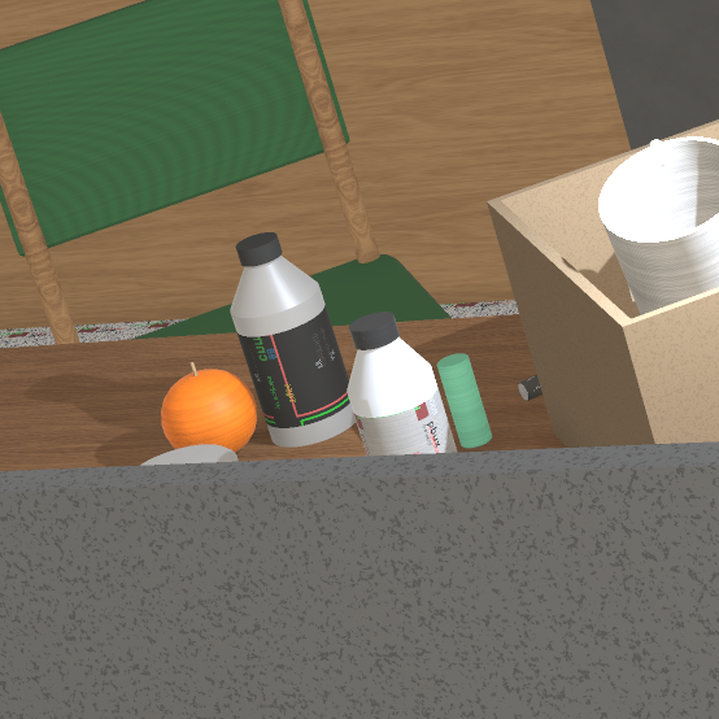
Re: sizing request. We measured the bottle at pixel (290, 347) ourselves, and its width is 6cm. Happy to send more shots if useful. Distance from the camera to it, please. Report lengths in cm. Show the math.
Real size = 6.0 cm (from the question)
Edge pixels: (243, 352), (329, 324)
Apparent size = sqrt((329 - 243)^2 + (352 - 324)^2) = 90 px
Focal length ≈ 3320 px
Depth = focal length * real size / apparent size = 3320 * 6.0 / 90 = 221.3 cm
